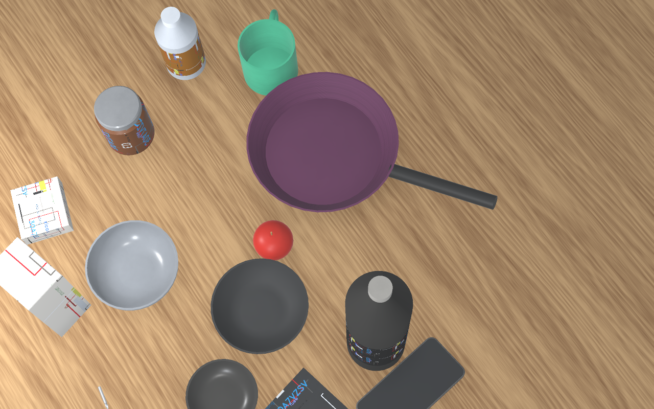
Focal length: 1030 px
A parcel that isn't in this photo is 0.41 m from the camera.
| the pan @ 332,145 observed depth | 1.65 m |
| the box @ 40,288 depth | 1.41 m |
